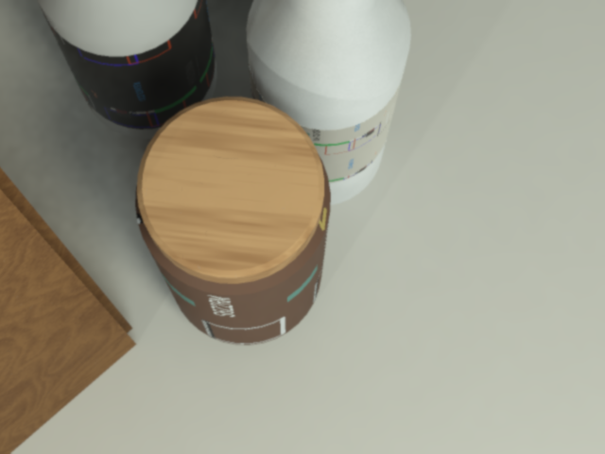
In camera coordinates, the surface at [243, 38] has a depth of 59.1 cm.
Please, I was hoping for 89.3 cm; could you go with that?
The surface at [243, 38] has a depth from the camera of 59.1 cm.
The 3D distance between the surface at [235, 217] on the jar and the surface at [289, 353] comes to 15.6 cm.
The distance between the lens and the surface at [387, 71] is 43.3 cm.
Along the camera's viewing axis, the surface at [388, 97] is 45.7 cm out.
